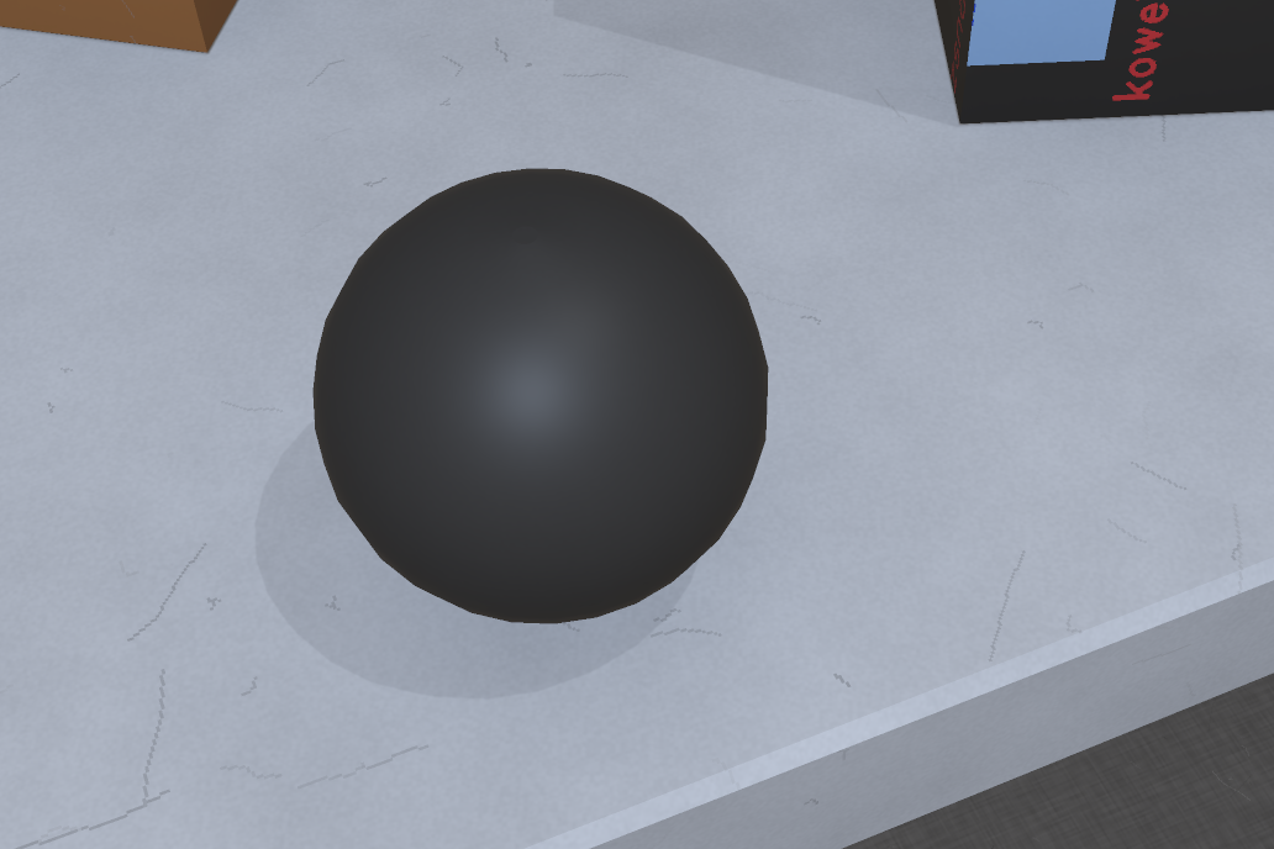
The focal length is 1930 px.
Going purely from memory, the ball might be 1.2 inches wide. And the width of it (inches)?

2

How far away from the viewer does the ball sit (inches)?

7.9

